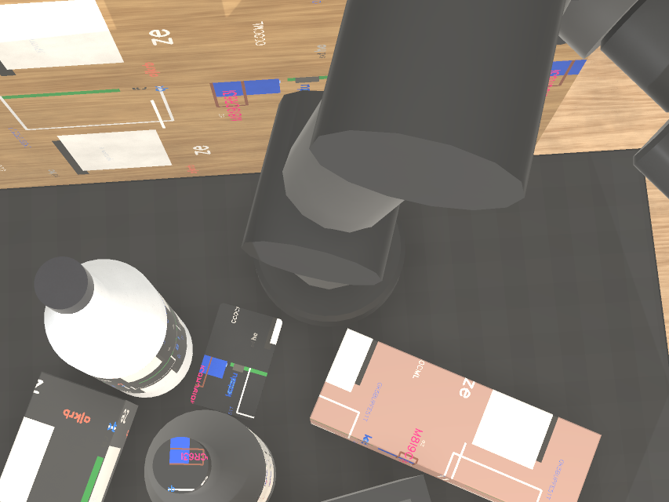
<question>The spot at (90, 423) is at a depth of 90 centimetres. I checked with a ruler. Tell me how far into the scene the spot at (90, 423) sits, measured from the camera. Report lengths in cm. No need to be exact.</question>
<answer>90 centimetres</answer>
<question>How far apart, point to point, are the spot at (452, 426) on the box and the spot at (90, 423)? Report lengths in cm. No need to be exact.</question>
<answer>29 centimetres</answer>
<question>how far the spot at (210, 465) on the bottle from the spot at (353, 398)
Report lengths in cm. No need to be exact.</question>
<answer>26 centimetres</answer>
